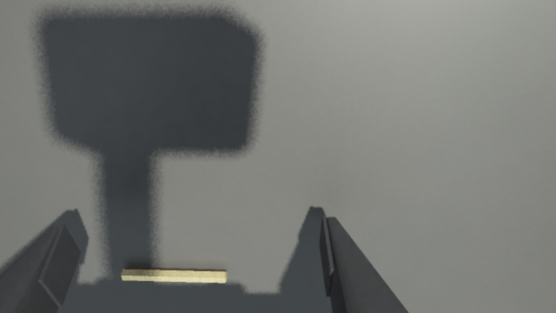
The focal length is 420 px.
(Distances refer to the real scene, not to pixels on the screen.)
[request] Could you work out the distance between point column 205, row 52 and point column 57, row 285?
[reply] roughly 0.065m
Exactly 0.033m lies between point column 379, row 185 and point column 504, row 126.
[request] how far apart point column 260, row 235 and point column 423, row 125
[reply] roughly 0.054m
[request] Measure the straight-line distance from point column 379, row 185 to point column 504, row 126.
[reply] 0.033m
